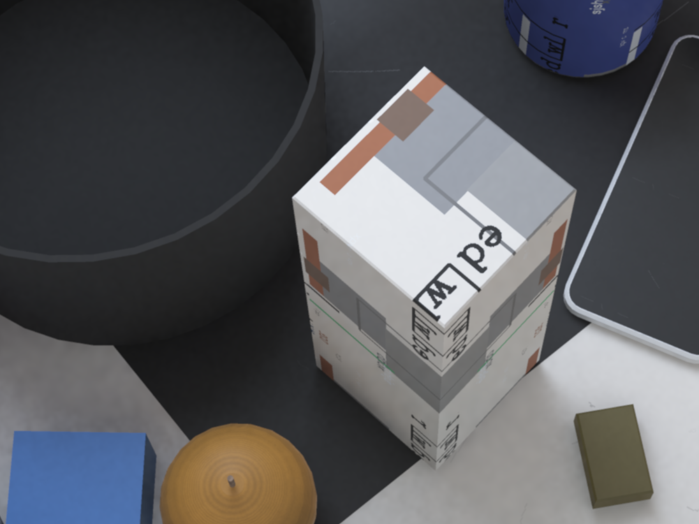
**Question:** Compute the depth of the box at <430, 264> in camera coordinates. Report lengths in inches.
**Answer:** 25.6

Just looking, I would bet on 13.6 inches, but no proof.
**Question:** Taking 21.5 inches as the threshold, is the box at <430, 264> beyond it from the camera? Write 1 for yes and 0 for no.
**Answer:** 1

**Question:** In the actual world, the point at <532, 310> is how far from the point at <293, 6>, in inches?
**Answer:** 7.6

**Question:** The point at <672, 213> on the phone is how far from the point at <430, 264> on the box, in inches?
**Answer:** 9.5

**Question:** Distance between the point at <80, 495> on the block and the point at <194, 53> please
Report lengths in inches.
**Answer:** 9

